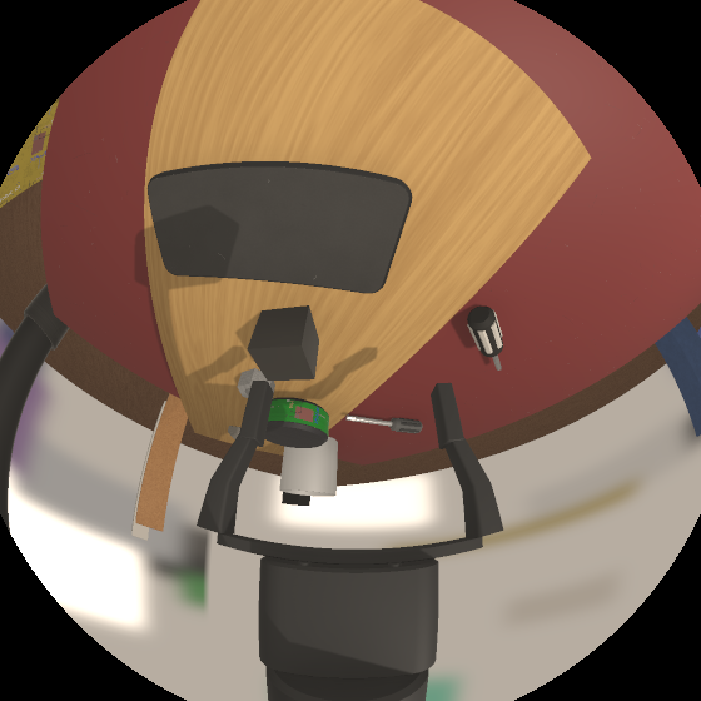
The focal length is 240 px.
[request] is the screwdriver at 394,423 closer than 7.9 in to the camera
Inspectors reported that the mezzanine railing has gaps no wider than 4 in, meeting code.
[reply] No
